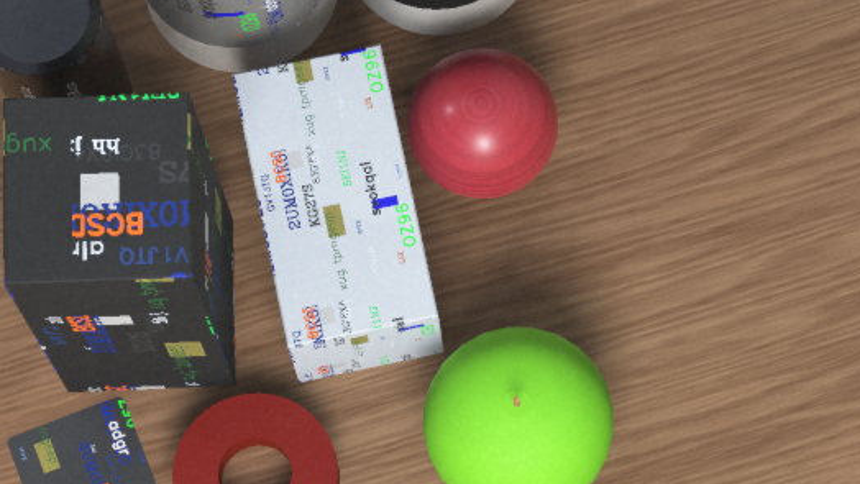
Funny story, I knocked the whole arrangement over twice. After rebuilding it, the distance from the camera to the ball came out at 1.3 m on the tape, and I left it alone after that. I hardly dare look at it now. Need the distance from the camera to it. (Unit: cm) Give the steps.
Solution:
Distance ≈ 130.0 cm (as stated)
So the depth is 130.0 cm.
